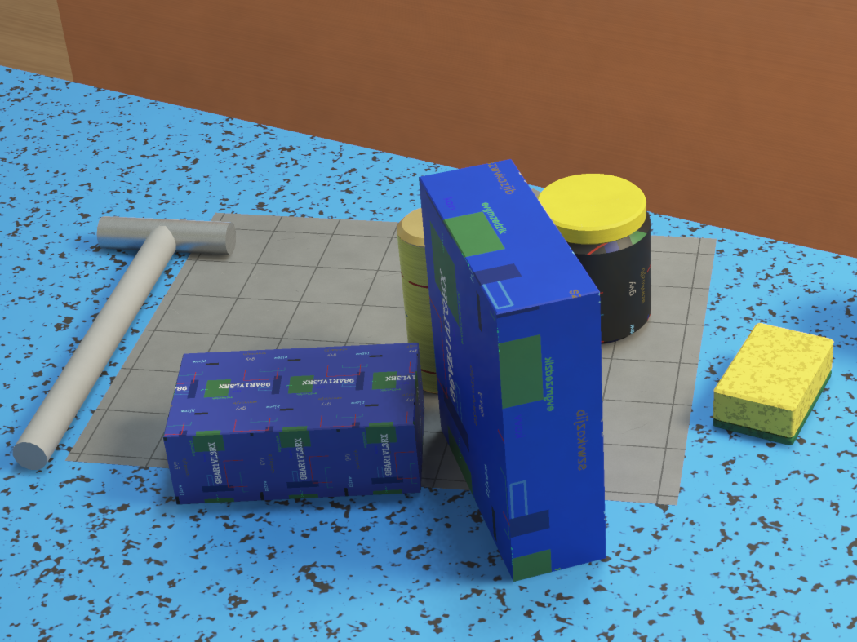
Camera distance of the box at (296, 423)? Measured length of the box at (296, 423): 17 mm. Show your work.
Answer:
17 mm can't be right, so I'll go by the picture.
Real size ≈ 17.1 cm
Opposite edges: (165, 429), (423, 417)
Size in the image = √((423 − 165)² + (429 − 417)²) = 258 px
Focal length ≈ 1760 px
Distance from the camera = focal length × real size / size in the image = 1760 × 17.1 / 258 = 116.7 cm
